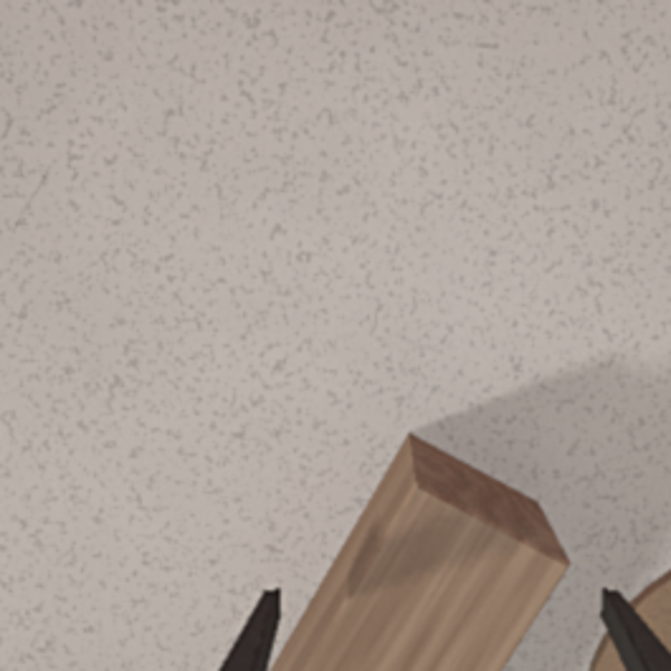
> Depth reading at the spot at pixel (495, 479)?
7.9 inches
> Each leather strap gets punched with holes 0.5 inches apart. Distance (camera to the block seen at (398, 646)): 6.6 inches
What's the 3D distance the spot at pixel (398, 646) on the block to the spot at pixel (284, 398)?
2.5 inches
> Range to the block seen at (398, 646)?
6.6 inches
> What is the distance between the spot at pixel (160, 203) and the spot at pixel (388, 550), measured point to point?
3.7 inches
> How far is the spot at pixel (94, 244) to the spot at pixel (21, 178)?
0.9 inches
